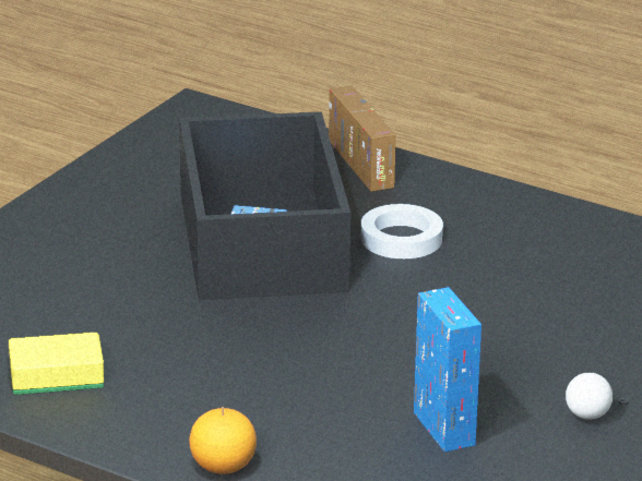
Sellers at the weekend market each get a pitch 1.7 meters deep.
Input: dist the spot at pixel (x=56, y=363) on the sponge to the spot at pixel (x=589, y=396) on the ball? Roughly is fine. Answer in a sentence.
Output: Measured point to point, the spot at pixel (x=56, y=363) on the sponge and the spot at pixel (x=589, y=396) on the ball are 0.7 meters apart.
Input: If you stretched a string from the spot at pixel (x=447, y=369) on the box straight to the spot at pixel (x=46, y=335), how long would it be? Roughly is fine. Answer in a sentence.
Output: The direct distance between the spot at pixel (x=447, y=369) on the box and the spot at pixel (x=46, y=335) works out to 0.6 meters.
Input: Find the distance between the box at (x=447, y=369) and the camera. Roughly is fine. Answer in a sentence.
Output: Seen from the camera, the box at (x=447, y=369) lies at a depth of 2.9 meters.
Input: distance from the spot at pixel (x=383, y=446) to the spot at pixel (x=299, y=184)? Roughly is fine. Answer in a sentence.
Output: Between the spot at pixel (x=383, y=446) and the spot at pixel (x=299, y=184), the distance is 0.7 meters.
